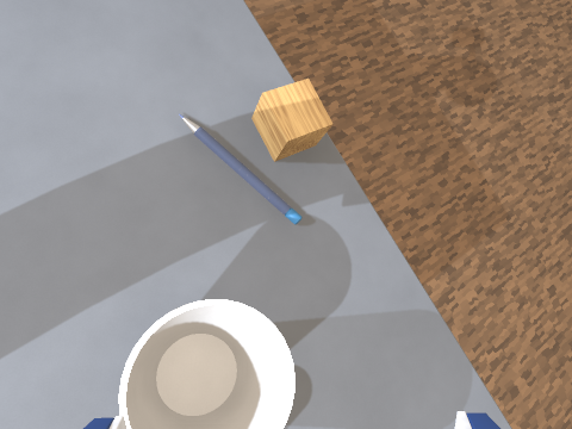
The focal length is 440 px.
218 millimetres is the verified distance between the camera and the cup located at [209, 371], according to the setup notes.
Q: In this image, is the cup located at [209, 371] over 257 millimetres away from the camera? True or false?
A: False
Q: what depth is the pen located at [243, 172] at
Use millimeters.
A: Depth: 247 millimetres.
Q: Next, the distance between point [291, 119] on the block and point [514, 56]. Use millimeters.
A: I get 1308 millimetres.
